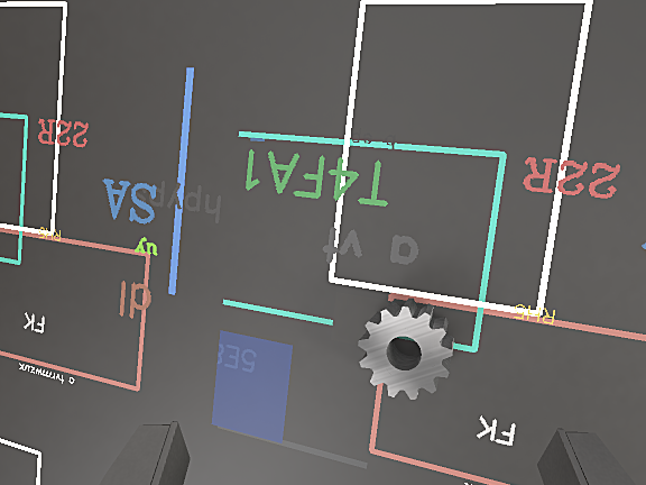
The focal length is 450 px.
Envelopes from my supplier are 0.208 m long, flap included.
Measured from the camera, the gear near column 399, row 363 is 0.182 m away.
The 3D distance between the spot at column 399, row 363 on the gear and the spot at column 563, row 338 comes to 0.065 m.
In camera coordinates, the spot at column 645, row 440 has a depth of 0.167 m.
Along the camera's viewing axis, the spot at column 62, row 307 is 0.25 m out.
